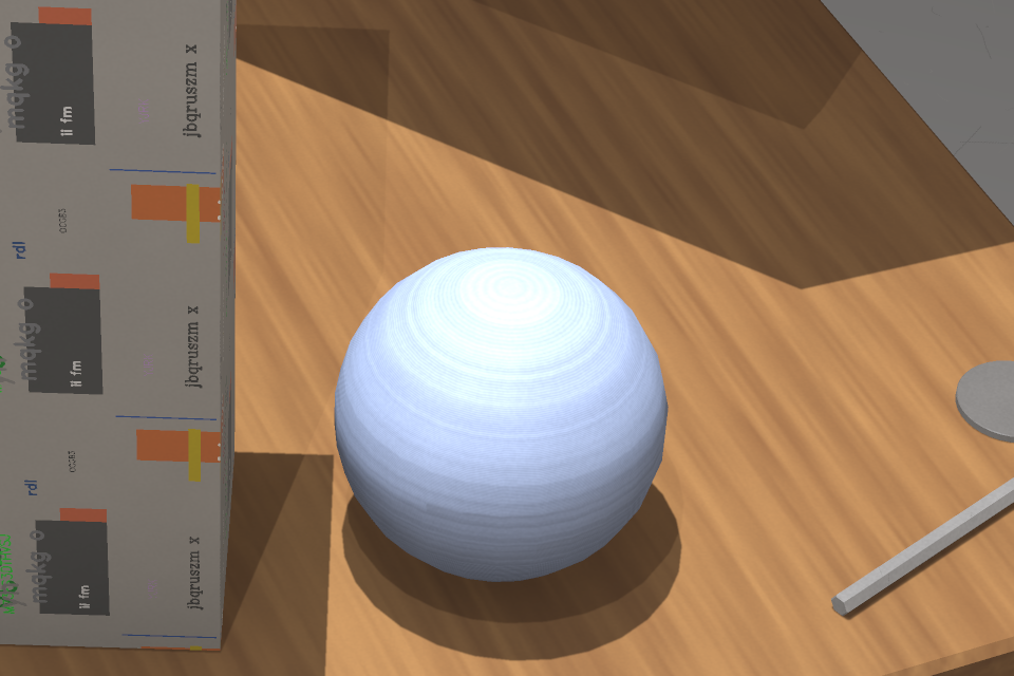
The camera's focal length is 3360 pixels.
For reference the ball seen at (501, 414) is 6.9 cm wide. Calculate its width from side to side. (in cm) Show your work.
True size = 6.9 cm (your figure)
There's nothing to calculate: the width is 6.9 cm.
